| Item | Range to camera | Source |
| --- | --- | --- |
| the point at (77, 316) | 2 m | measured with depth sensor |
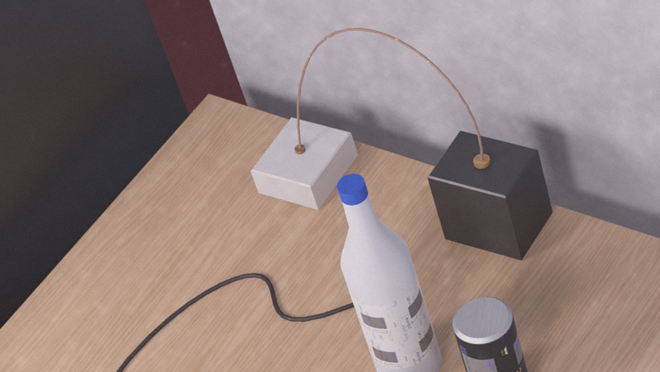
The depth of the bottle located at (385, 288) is 1.8 m.
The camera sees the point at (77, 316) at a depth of 2 m.
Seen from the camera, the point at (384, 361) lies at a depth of 1.8 m.
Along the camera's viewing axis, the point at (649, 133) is 1.9 m out.
